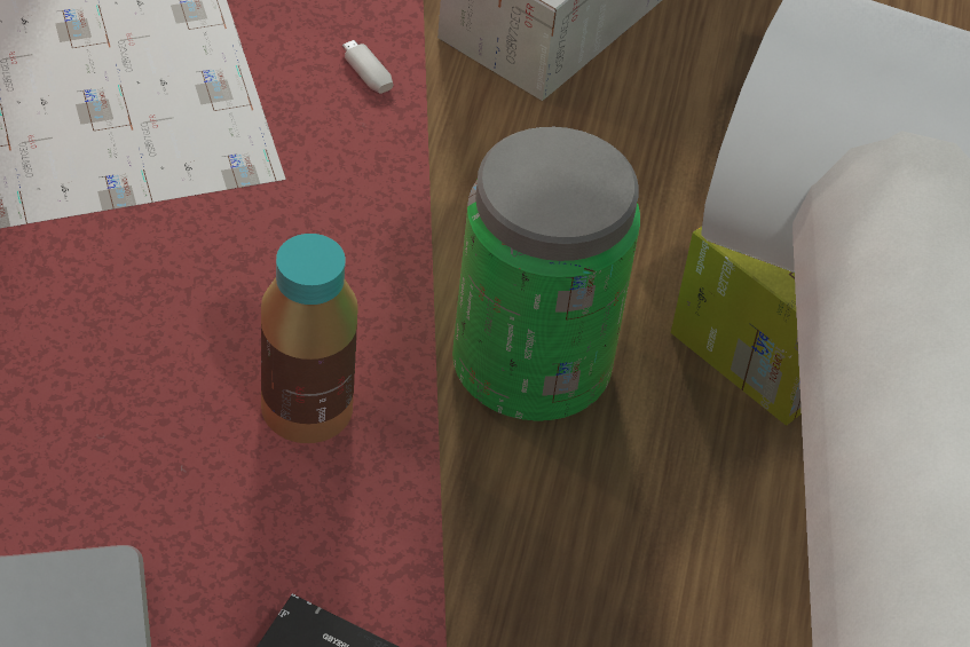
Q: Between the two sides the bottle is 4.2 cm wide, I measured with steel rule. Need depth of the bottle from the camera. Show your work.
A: Actual size = 4.2 cm (given)
Endpoints: (261, 338), (355, 338)
Apparent size = 355 - 261 = 94 px
Focal length ≈ 2210 px
Distance = focal length · actual size / apparent size = 2210 · 4.2 / 94 = 98.7 cm
